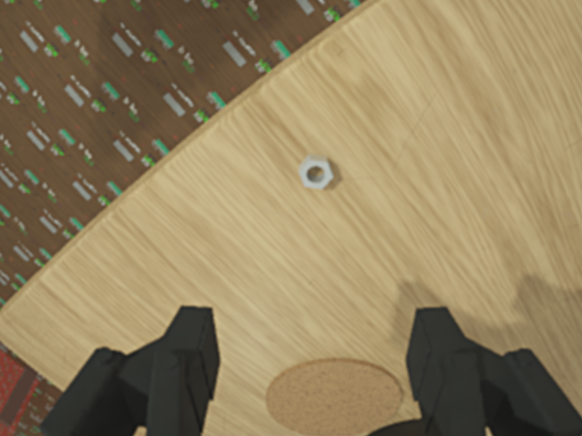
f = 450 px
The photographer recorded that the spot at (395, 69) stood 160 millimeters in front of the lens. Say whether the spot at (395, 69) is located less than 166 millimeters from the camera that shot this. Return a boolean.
True
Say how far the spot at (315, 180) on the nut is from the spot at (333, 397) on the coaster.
Straight line: 146 millimeters.
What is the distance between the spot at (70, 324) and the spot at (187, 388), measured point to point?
I get 196 millimeters.
